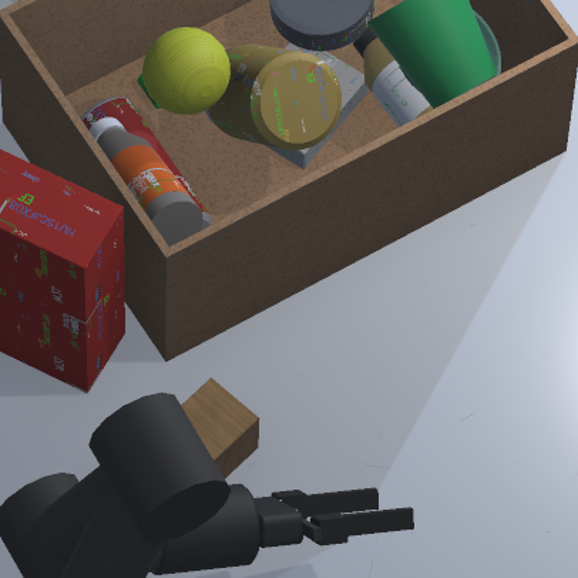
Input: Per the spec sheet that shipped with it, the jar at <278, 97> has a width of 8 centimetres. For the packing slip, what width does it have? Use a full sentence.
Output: The width of the jar at <278, 97> is 8 centimetres.
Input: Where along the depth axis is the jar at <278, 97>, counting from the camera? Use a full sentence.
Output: The jar at <278, 97> sits 361 centimetres from the camera.
